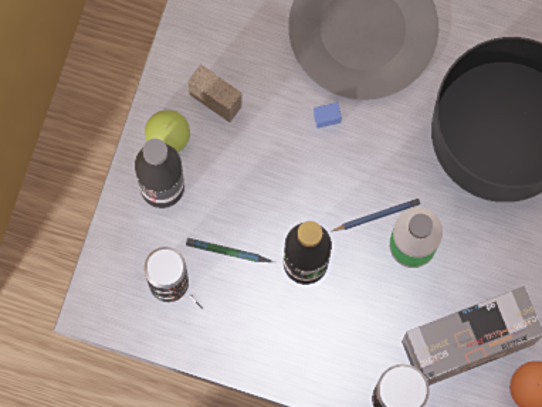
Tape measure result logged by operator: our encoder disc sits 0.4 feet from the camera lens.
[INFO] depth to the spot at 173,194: 9.7 feet
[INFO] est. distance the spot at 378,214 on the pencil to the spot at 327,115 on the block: 0.5 feet
